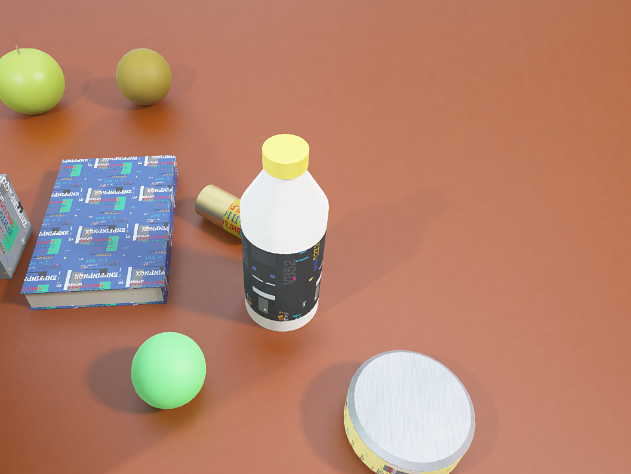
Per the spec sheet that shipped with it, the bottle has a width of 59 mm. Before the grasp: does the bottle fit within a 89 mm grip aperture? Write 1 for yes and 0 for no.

1

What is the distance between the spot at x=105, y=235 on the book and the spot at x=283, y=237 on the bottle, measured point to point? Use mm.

about 201 mm

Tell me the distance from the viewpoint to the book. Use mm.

about 483 mm

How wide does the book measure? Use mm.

about 121 mm

